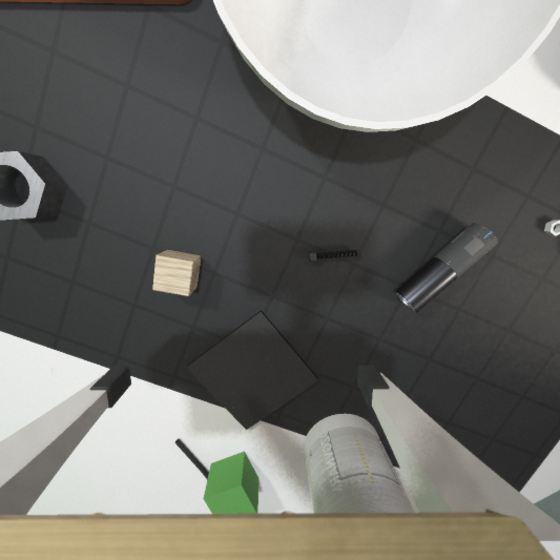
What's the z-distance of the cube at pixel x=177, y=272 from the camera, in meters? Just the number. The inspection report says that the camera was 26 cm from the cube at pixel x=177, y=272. 0.26
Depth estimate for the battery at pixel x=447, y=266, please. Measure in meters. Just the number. 0.275
